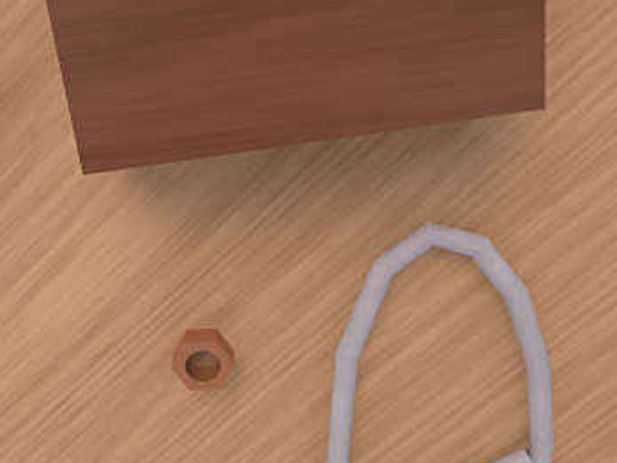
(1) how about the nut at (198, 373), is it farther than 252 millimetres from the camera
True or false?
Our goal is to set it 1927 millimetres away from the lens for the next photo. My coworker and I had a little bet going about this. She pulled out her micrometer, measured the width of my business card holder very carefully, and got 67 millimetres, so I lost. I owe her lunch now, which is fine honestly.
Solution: False.
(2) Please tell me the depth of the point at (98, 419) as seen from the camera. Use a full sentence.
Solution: The depth at the point at (98, 419) is 198 millimetres.
